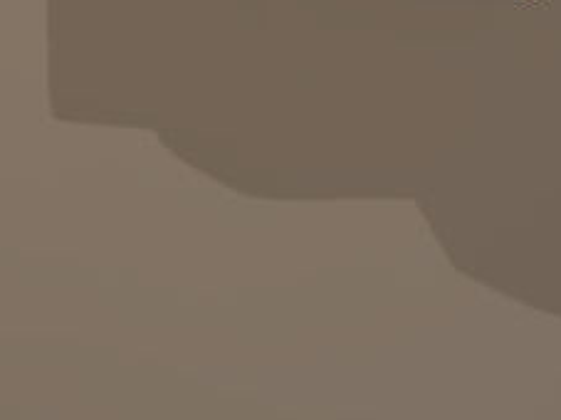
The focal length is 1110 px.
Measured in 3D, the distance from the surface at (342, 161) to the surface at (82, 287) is 6.6 centimetres.
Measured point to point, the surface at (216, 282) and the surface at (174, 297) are 1 centimetre apart.
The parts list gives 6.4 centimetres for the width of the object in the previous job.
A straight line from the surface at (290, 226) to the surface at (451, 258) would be 4 centimetres long.
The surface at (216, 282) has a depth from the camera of 26.1 centimetres.
